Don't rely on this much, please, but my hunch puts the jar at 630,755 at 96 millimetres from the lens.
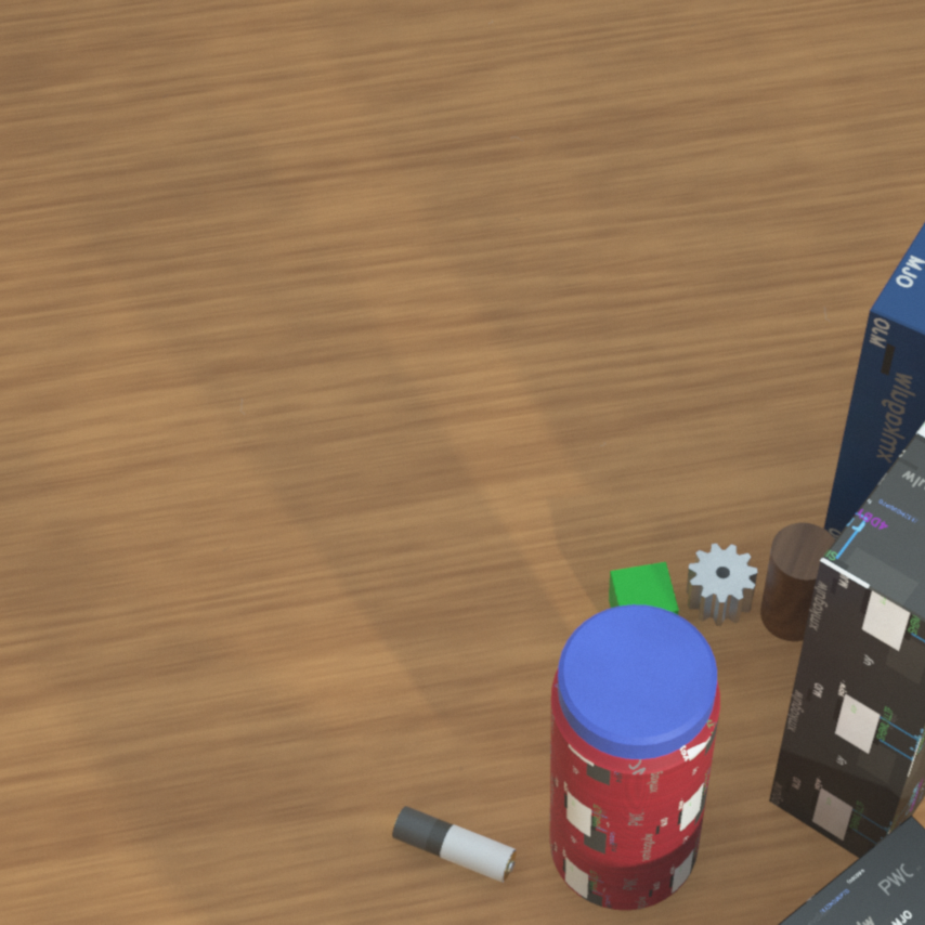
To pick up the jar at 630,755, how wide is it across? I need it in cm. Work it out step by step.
Distance from the camera ~ 74.4 cm
Endpoints: (550, 756), (711, 758)
Size in the image = sqrt((711 - 550)**2 + (758 - 756)**2) = 161 px
Focal length ~ 2040 px
True size = distance from the camera * size in the image / focal length = 74.4 * 161 / 2040 = 5.9 cm
